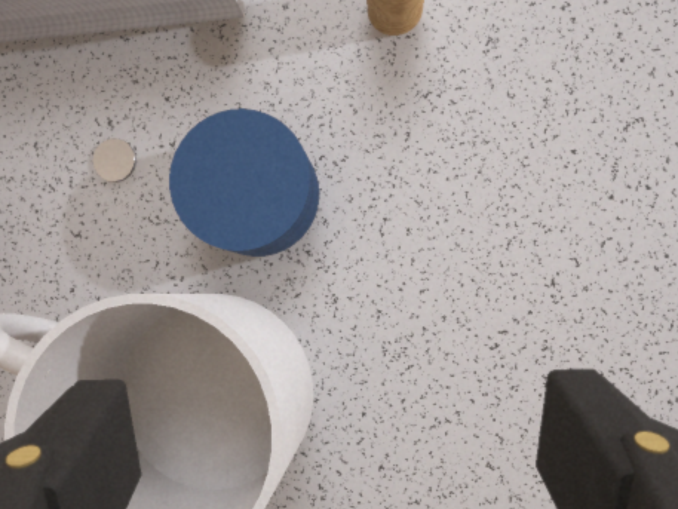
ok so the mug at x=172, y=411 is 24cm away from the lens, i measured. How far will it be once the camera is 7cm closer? 17cm
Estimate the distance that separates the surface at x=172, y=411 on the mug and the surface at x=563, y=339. 16.7cm
